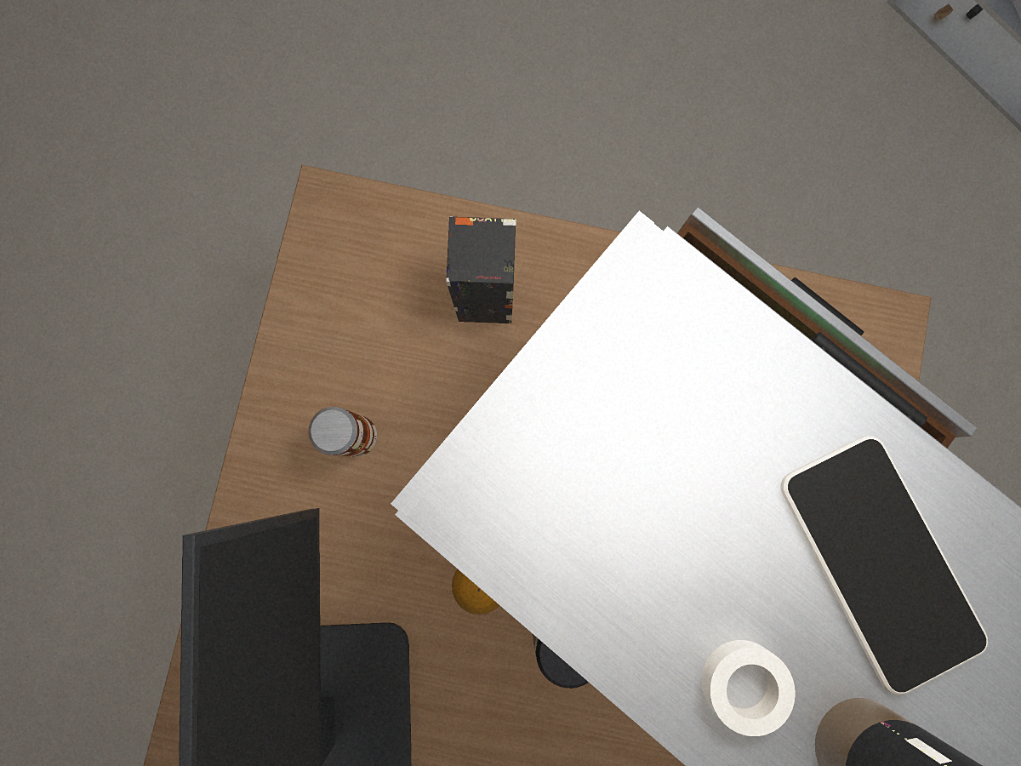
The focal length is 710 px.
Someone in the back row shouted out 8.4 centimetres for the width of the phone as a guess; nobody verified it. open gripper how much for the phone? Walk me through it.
Depth ≈ 44.9 cm
Endpoints: (833, 590), (933, 538)
Apparent size = √((933 − 833)² + (590 − 538)²) = 113 px
True size = depth × apparent size / focal length = 44.9 × 113 / 710 = 7.1 cm
